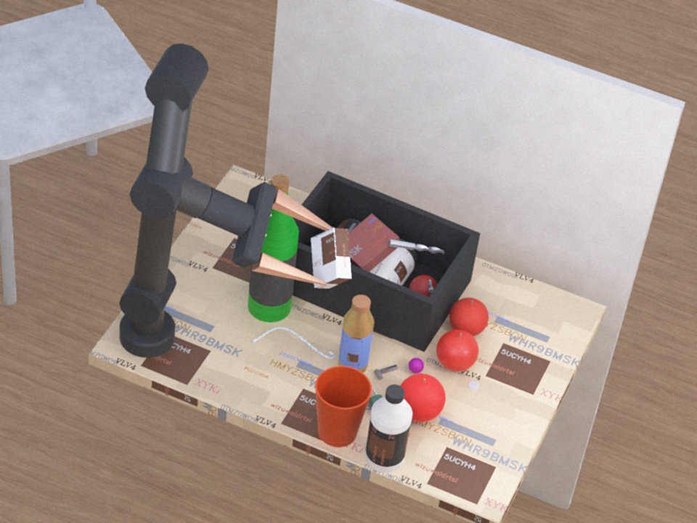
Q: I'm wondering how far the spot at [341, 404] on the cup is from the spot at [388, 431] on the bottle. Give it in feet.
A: They're about 0.5 feet apart.
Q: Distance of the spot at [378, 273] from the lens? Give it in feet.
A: The depth is 10.6 feet.
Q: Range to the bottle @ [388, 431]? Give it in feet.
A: Roughly 9.7 feet from the viewpoint.
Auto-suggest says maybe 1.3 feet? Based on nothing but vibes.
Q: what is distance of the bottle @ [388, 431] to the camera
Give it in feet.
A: It's 9.7 feet away.
